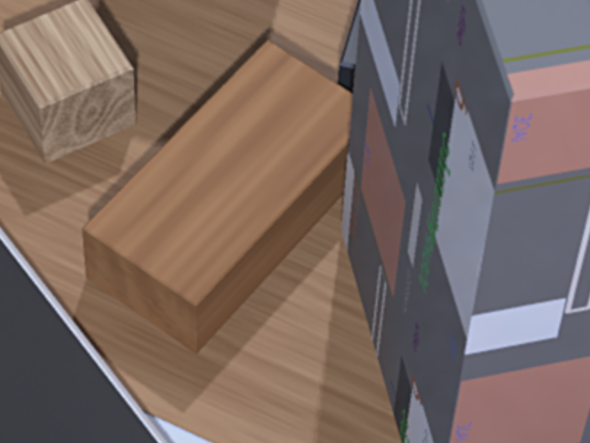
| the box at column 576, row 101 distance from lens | 40.6 centimeters |
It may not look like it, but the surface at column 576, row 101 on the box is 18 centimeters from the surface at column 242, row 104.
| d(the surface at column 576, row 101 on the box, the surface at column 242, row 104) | 18 centimeters |
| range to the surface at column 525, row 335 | 44.8 centimeters |
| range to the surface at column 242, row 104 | 55.5 centimeters |
